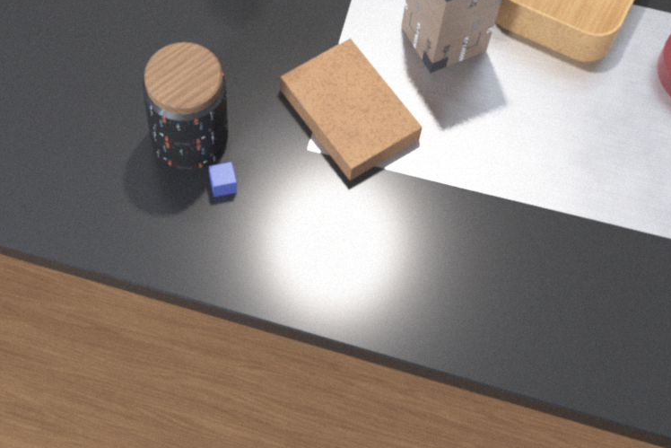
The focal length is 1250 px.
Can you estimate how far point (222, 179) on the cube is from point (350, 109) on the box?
15.4 centimeters
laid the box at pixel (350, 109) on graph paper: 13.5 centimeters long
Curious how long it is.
13.5 centimeters
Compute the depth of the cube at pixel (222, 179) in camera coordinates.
126.9 centimeters
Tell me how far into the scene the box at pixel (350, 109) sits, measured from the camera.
130.5 centimeters
